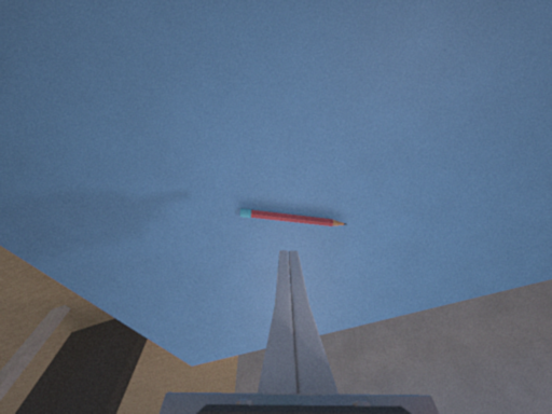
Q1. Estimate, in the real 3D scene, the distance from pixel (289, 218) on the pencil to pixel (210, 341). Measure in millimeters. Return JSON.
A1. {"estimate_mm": 339}

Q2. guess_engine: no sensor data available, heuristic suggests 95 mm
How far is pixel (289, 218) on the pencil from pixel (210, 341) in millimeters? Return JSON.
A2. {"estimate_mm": 339}

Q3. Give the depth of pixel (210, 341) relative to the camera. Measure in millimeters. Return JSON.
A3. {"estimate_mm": 443}

